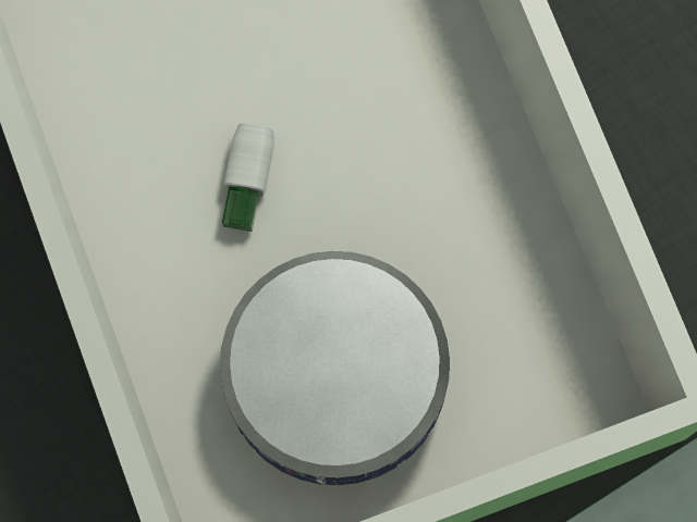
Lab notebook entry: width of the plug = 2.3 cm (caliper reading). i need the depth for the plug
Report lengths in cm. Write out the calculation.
Physical size ≈ 2.3 cm (from the question)
Edge pixels: (225, 173), (267, 181)
Apparent size = √((267 − 225)² + (181 − 173)²) = 43 px
Focal length ≈ 1910 px
Depth = focal length × physical size / apparent size = 1910 × 2.3 / 43 = 102.2 cm
